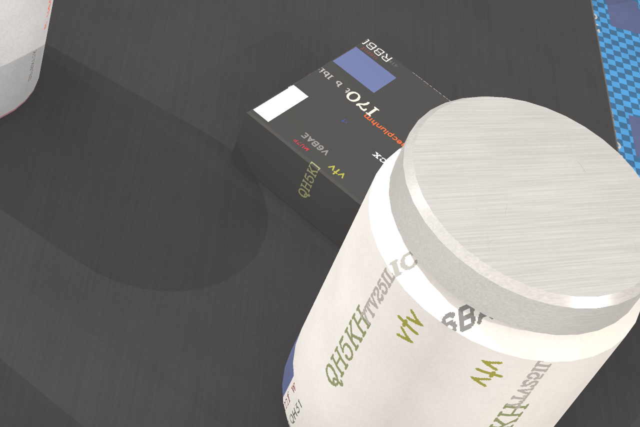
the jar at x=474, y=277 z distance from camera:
0.3 meters
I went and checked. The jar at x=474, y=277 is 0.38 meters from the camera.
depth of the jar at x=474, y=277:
0.38 meters
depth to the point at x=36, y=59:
0.54 meters
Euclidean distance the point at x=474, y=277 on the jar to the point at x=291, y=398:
0.12 meters
